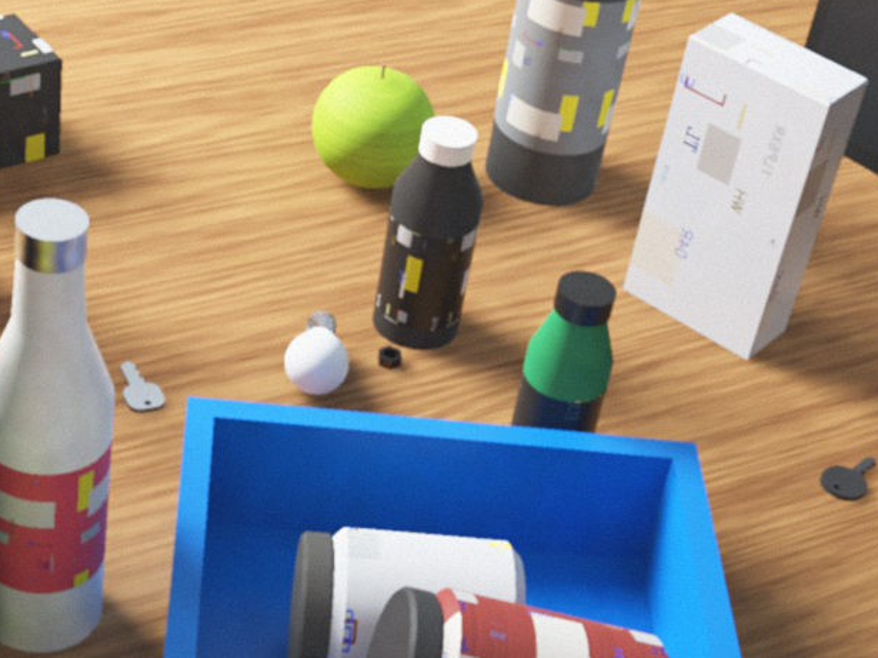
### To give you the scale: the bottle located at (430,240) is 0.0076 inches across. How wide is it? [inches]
It looks closer to 2 inches, so I'd double-check that 0.0076 inches.

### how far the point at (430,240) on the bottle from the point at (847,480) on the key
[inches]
about 10.7 inches

